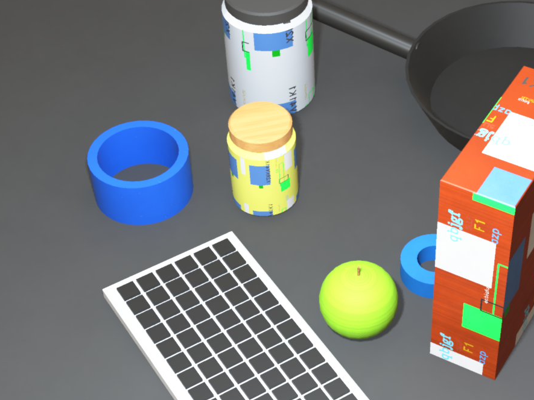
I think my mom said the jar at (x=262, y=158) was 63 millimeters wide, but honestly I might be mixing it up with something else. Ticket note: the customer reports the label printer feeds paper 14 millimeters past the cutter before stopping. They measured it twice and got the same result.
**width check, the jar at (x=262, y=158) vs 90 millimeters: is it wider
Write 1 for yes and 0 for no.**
0

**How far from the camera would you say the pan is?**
1371 millimeters

